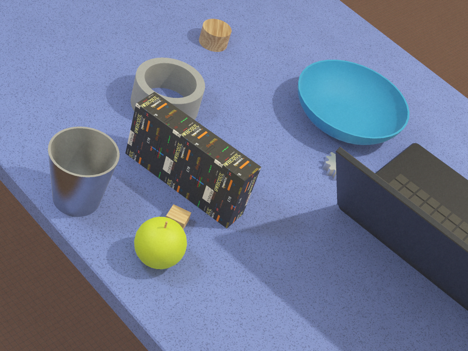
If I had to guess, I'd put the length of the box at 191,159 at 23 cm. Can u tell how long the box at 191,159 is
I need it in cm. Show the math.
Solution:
Depth ≈ 103.4 cm
Endpoints: (132, 119), (248, 200)
Size in pixels = √((248 - 132)² + (200 - 119)²) = 141 px
Focal length ≈ 800 px
Actual size = depth · size in pixels / focal length = 103.4 · 141 / 800 = 18.2 cm
